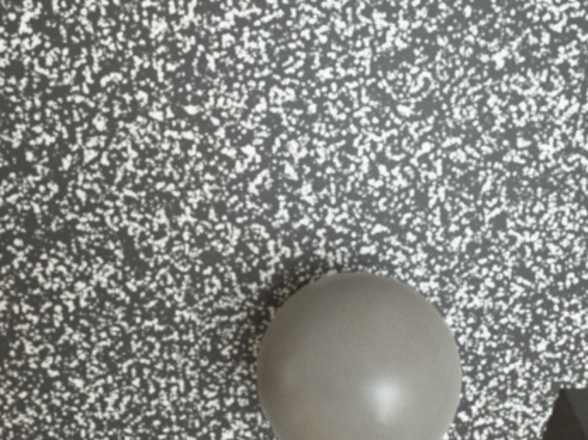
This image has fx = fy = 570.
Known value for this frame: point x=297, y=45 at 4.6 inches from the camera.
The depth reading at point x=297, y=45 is 4.6 inches.
